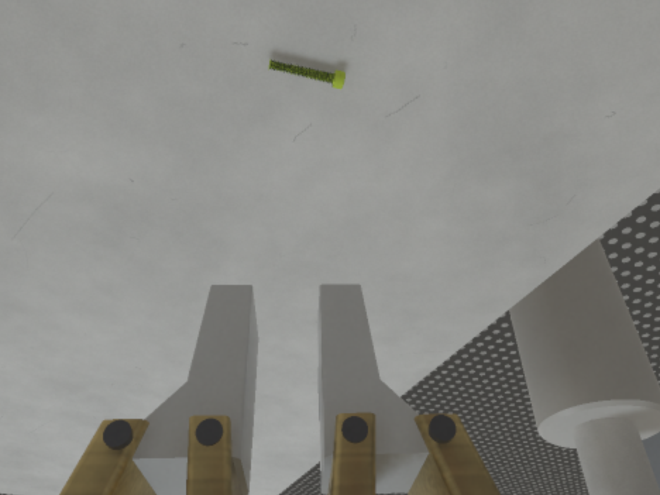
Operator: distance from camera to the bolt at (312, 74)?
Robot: 18.4 cm
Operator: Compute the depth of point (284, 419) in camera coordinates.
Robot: 43.5 cm
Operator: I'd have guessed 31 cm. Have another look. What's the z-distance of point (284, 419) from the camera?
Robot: 43.5 cm
